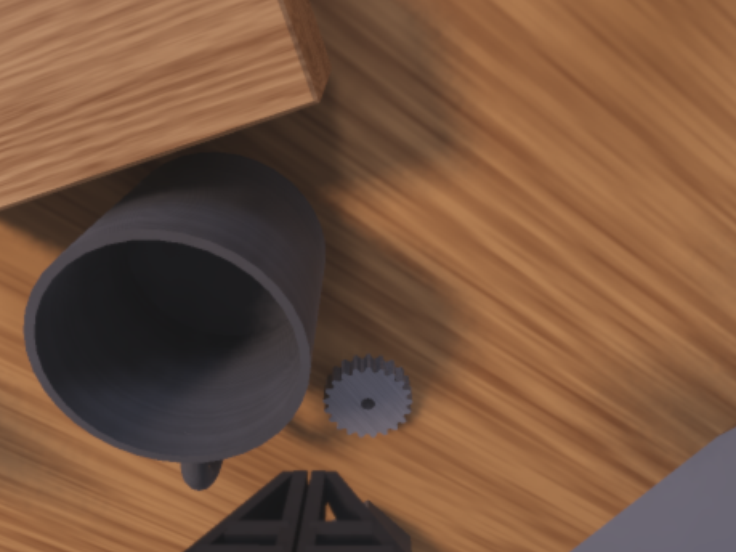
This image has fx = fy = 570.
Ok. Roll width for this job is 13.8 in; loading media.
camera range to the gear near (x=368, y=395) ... 10.1 in.
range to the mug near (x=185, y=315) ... 9.6 in.
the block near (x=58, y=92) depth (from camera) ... 5.6 in.
